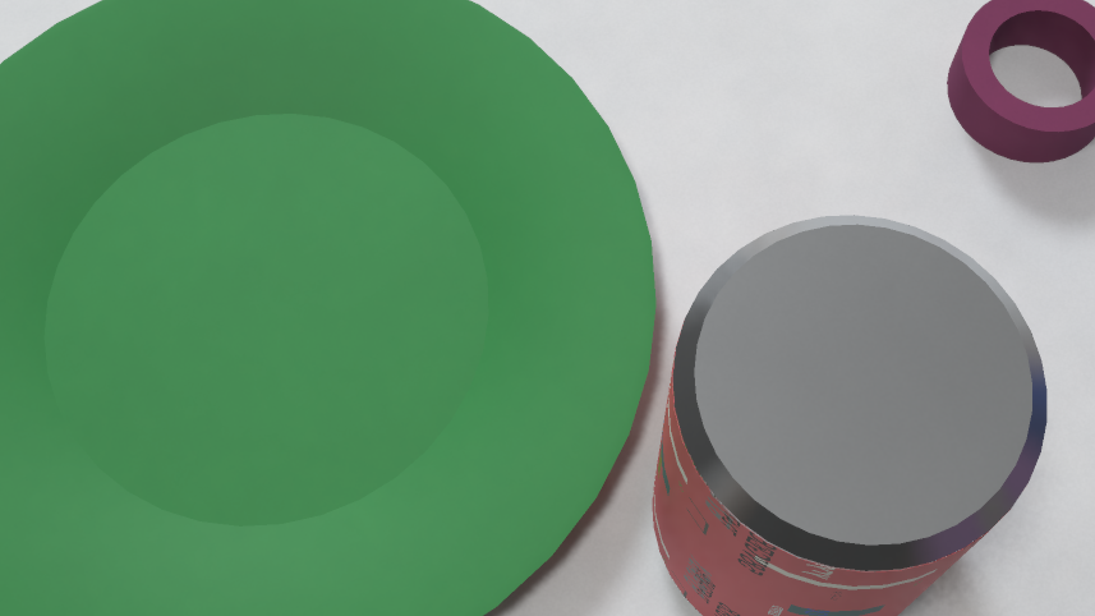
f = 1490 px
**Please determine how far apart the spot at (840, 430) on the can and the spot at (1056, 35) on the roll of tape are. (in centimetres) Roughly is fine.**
20 cm

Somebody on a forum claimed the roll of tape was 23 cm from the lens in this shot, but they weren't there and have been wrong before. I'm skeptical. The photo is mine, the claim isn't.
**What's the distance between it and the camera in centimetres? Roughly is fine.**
44 cm

